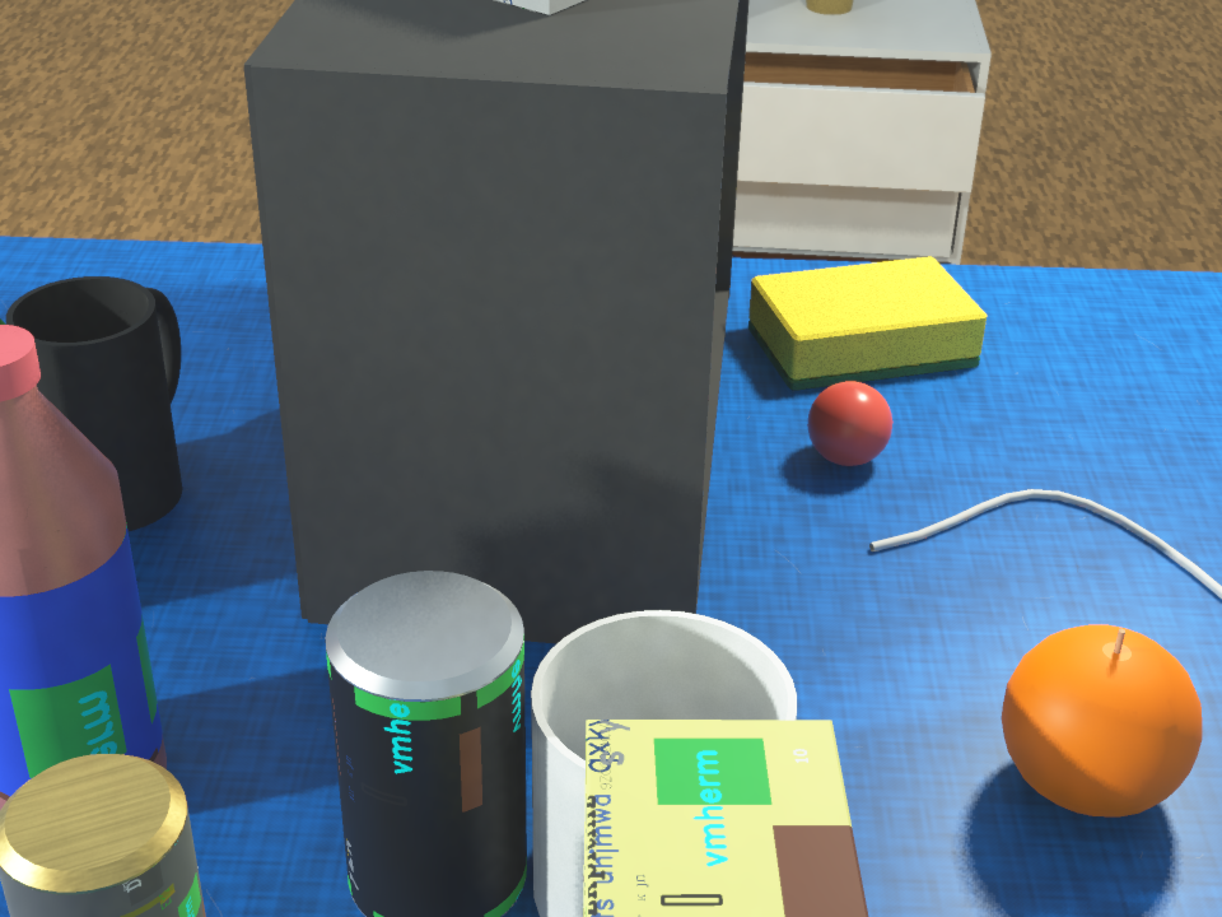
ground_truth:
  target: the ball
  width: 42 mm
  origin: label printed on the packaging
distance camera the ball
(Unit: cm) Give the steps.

Real size ≈ 4.2 cm (your figure)
Edge pixels: (807, 423), (891, 423)
Apparent size = 891 − 807 = 84 px
Focal length ≈ 1700 px
Distance = focal length × real size / apparent size = 1700 × 4.2 / 84 = 85.0 cm
